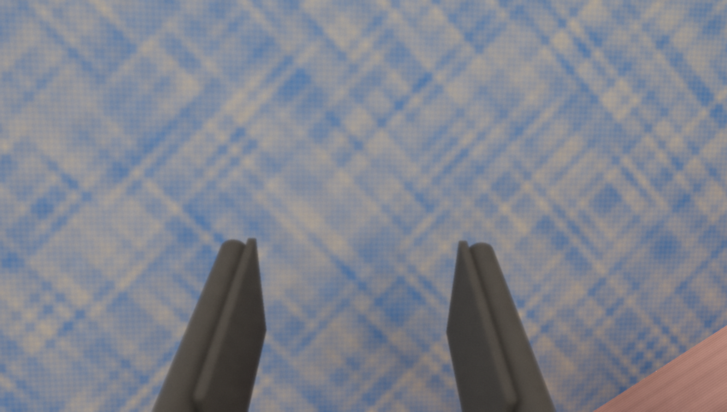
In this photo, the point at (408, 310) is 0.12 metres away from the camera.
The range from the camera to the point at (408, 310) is 0.12 metres.
